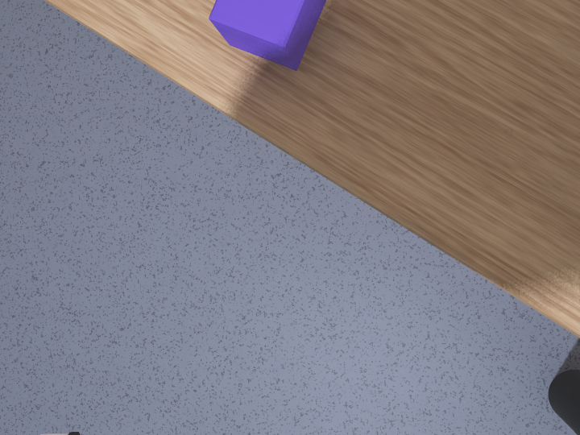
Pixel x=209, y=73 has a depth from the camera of 211 mm.
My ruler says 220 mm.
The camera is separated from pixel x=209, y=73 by 220 mm.
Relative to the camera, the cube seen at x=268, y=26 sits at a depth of 187 mm.
